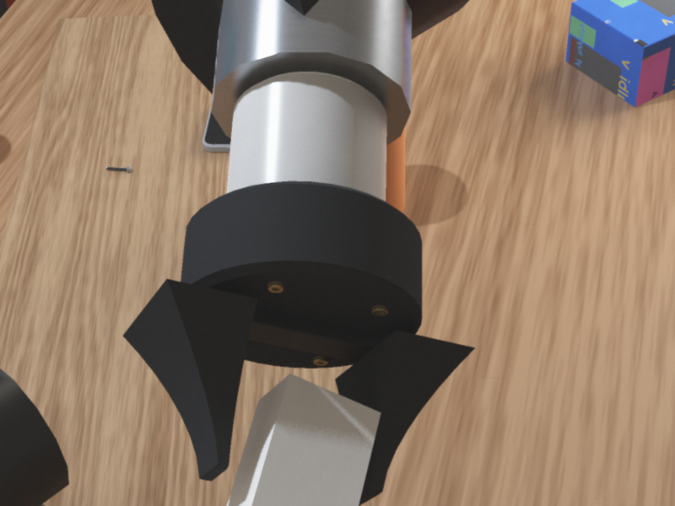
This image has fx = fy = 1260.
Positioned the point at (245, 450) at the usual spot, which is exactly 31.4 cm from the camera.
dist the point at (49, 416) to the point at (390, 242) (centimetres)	46.8
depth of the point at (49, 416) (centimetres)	73.2
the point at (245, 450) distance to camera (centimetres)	31.4
